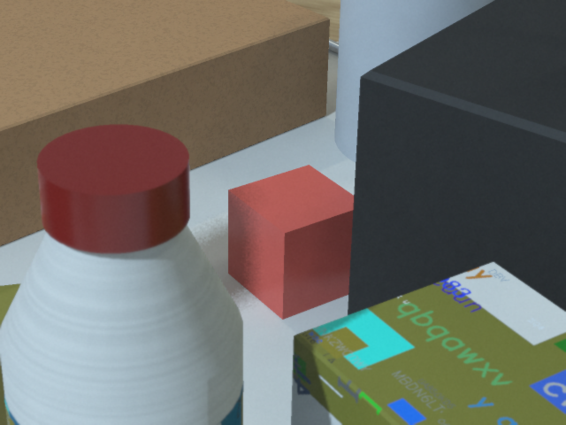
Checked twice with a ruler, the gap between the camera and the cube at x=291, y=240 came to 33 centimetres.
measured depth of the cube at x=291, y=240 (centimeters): 33
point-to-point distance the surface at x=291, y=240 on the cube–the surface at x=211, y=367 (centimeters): 13
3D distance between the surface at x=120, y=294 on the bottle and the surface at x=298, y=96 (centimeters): 24
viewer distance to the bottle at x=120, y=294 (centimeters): 20
